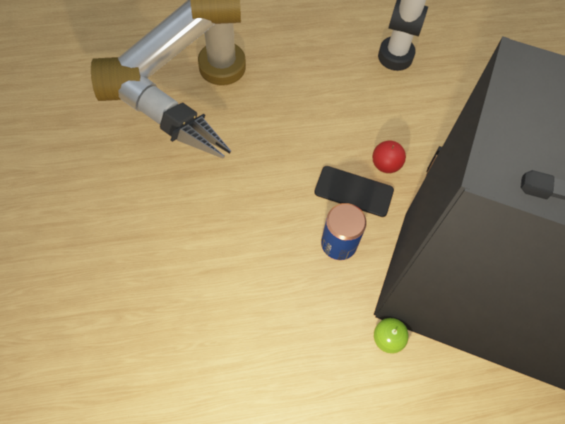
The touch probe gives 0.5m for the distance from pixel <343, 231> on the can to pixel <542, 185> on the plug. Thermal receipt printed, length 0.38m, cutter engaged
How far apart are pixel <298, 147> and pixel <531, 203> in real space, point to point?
I get 0.74m.
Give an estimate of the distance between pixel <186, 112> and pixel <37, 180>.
I get 0.4m.
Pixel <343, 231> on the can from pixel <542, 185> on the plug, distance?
I get 0.5m.
